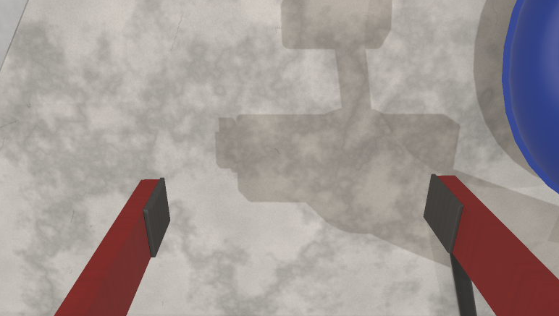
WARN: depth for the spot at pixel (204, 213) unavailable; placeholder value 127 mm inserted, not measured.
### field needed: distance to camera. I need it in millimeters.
approx. 241 millimeters

